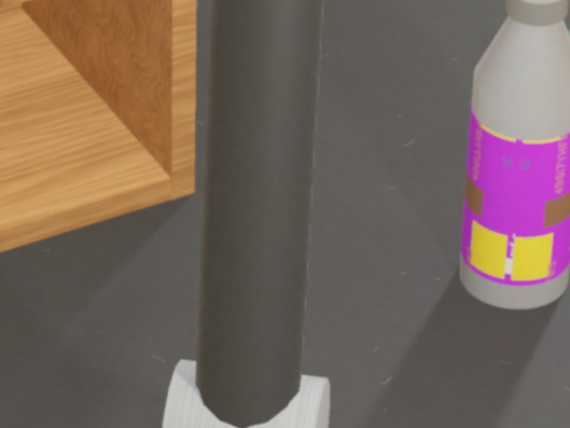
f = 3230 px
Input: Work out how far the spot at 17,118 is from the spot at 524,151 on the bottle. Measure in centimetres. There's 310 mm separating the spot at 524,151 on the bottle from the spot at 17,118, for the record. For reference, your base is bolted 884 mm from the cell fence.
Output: 31 cm.
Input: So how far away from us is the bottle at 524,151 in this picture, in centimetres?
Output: 160 cm.
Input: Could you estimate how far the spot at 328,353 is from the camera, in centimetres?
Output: 163 cm.
